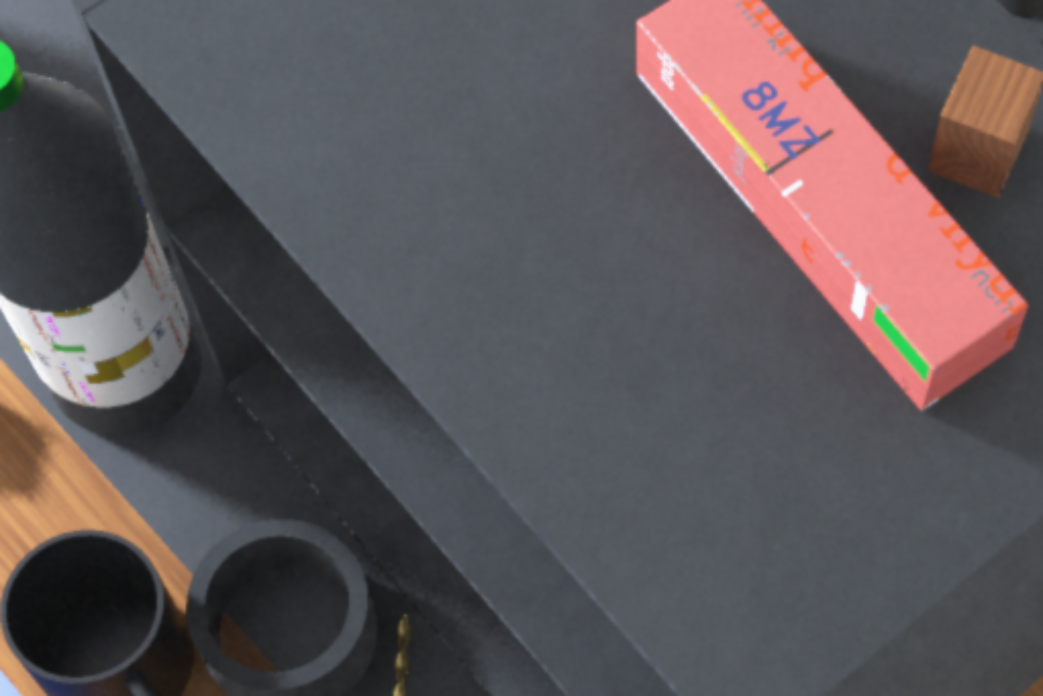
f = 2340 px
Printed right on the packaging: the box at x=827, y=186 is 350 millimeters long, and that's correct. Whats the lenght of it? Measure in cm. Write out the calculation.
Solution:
Real size ≈ 35.0 cm, as given
There's nothing to calculate: the length is 35.0 cm.
